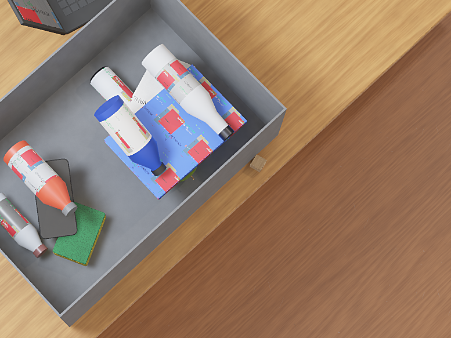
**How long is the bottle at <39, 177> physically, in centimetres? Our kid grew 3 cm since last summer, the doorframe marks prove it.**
18 cm end to end.

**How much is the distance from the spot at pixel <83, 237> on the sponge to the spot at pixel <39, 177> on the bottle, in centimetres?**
Around 18 cm.

